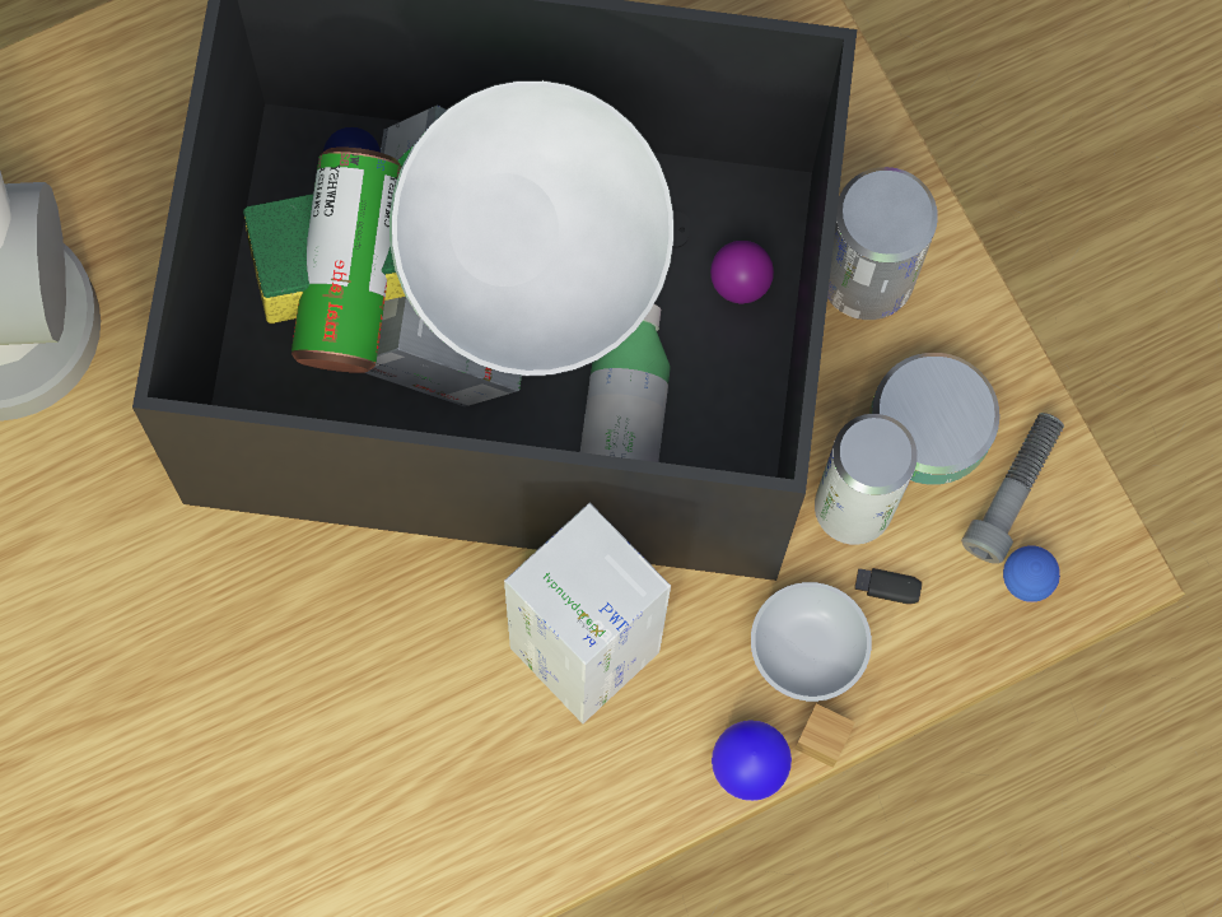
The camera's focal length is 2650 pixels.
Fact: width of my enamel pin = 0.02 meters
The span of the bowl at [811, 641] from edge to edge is 0.08 meters.
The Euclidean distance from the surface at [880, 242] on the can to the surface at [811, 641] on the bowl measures 0.27 meters.
